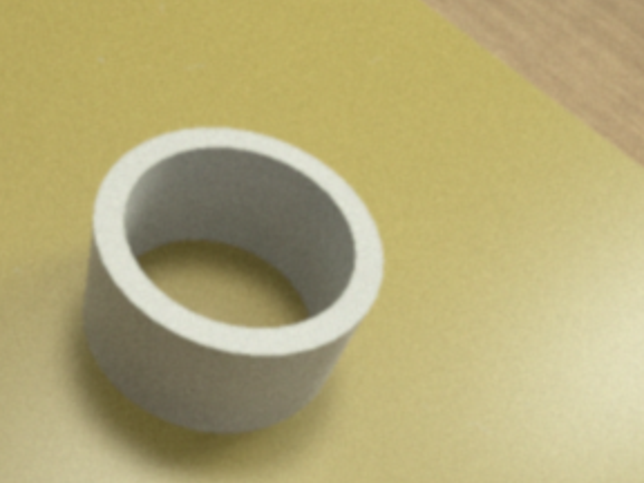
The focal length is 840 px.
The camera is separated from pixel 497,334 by 341 mm.
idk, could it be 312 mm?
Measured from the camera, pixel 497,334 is 341 mm away.
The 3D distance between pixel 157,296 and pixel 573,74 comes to 1995 mm.
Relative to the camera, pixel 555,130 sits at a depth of 441 mm.
